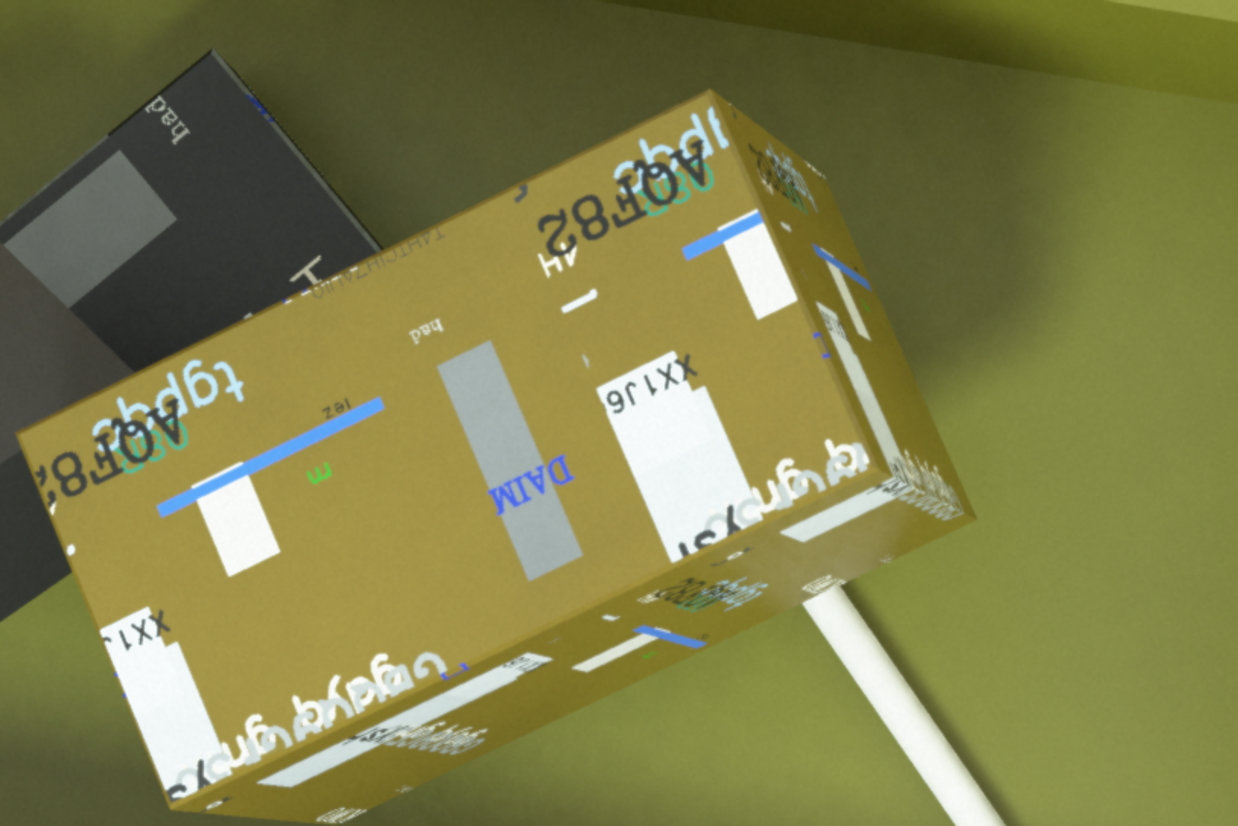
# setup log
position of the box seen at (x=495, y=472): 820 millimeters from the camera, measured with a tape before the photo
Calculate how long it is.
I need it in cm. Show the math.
Depth ≈ 82.0 cm (your figure)
Edges: (107, 654), (873, 290)
Size in pixels = √((873 - 107)² + (654 - 290)²) = 848 px
Focal length ≈ 4400 px
Real size = depth × size in pixels / focal length = 82.0 × 848 / 4400 = 15.8 cm
